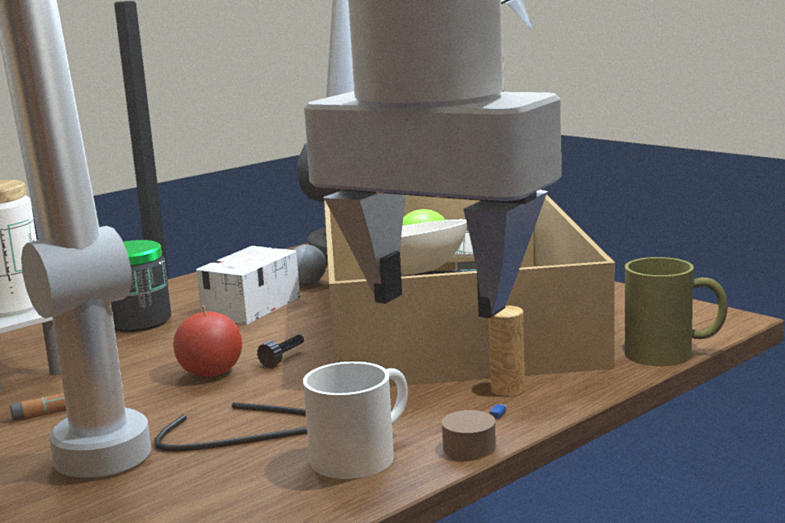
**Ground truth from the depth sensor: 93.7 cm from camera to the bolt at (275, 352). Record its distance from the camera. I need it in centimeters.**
93.7 cm.

